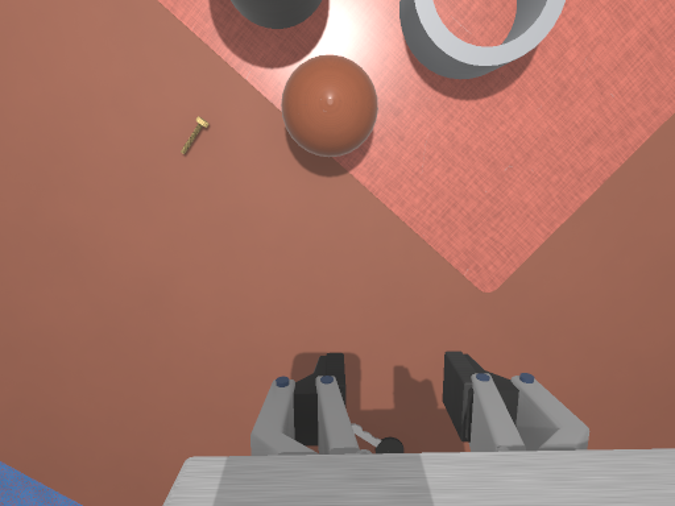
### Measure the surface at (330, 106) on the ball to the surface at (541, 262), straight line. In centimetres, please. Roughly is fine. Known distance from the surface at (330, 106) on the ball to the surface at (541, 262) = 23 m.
That 23 m doesn't fit this picture. I'd estimate 23 cm.

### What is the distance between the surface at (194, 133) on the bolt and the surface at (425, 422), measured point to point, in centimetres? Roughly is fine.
about 33 cm

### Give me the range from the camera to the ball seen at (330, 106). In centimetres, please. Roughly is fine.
about 25 cm

